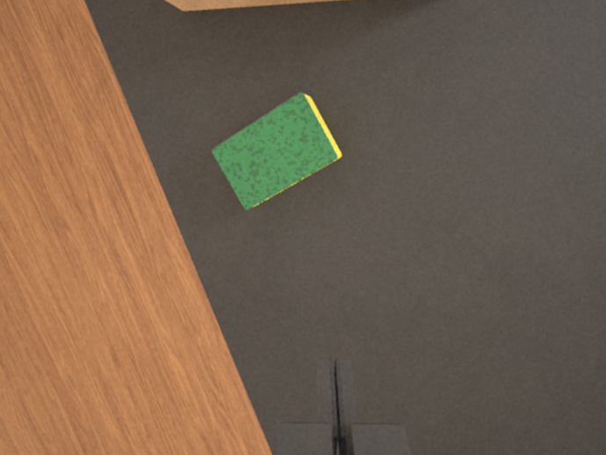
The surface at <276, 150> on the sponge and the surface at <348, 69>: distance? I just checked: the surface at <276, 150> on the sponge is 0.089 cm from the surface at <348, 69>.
That 0.089 cm doesn't fit this picture. I'd estimate 0.089 metres.
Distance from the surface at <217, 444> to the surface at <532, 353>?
1.333 metres
